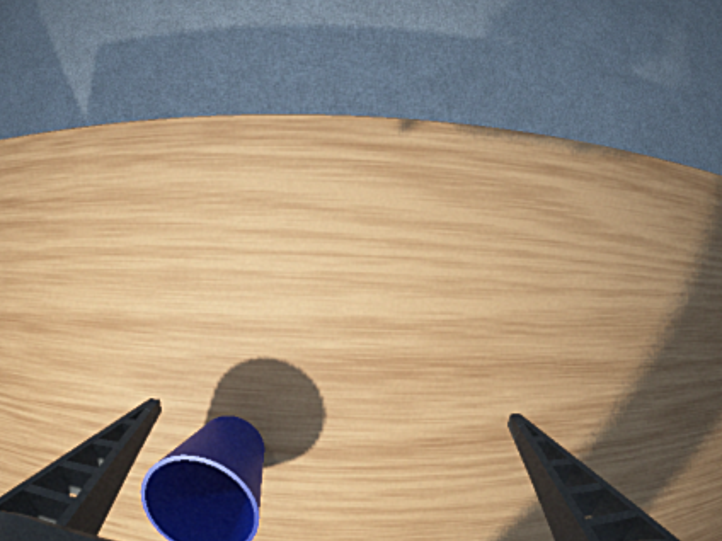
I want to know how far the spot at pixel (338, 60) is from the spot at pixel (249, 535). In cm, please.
113 cm

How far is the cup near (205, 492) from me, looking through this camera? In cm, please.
30 cm

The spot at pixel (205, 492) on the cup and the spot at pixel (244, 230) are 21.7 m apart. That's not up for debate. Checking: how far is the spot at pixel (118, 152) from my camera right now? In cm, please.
32.2 cm

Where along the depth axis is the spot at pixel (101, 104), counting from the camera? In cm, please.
105.1 cm

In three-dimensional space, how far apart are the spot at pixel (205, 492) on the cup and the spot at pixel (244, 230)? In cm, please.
I think there's been a mix-up: it looks like 21.7 cm, not 21.7 m.

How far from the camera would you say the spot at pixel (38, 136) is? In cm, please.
31.6 cm

